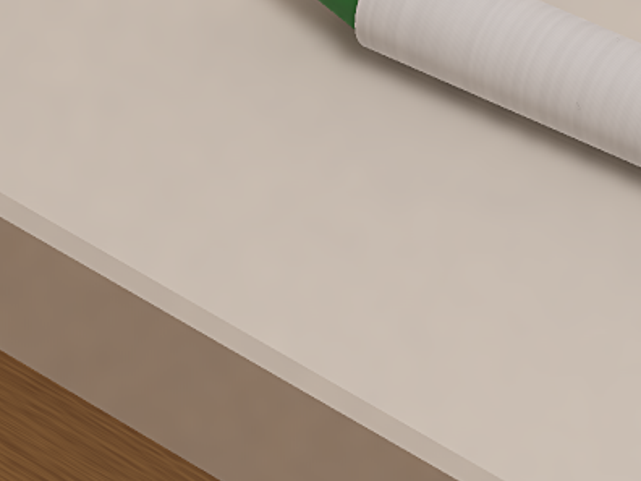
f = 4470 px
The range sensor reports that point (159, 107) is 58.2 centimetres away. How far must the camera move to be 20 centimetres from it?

38.2 centimetres

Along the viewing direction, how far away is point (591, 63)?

56.6 centimetres

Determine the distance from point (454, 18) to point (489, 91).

1 centimetre

